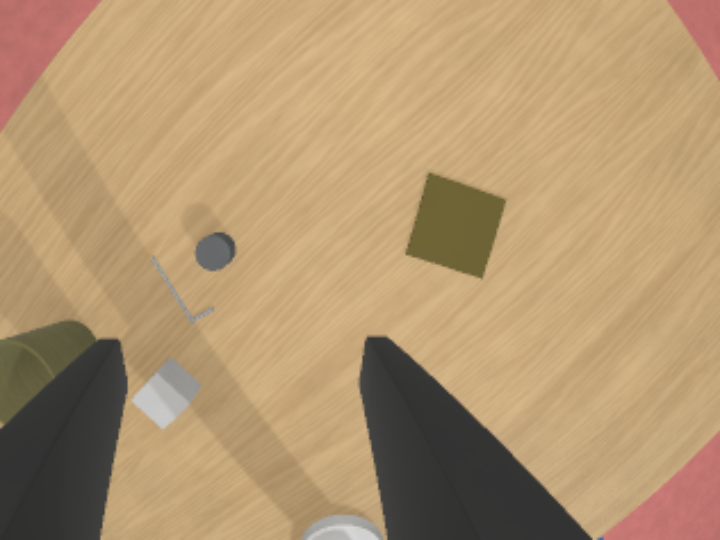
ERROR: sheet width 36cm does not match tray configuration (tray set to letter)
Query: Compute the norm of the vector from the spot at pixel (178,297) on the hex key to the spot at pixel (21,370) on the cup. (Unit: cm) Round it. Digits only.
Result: 17
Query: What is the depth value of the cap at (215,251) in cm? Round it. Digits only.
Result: 37
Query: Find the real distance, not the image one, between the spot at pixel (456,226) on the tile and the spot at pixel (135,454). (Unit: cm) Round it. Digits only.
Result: 38
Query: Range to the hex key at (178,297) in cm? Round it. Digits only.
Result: 39
